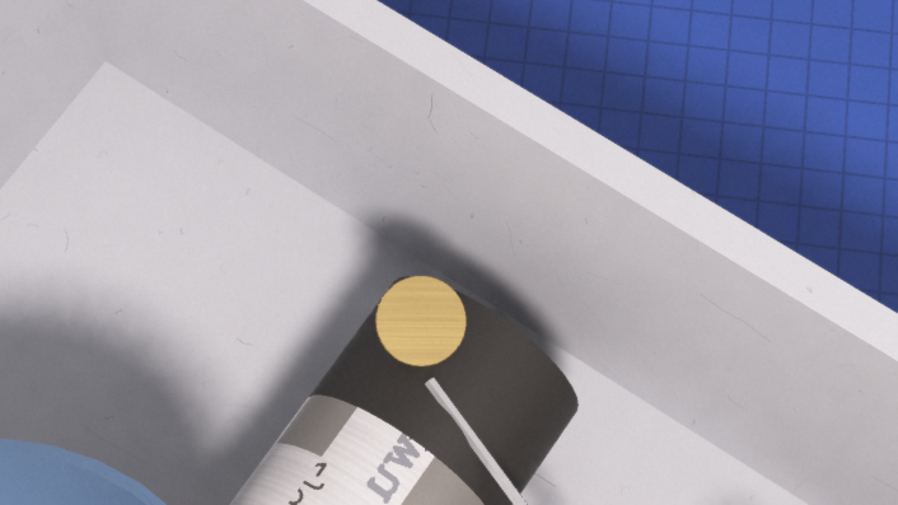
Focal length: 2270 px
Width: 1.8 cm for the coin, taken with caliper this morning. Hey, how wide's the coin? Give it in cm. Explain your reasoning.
Actual span ~ 1.8 cm, as given
Answer: 1.8 cm
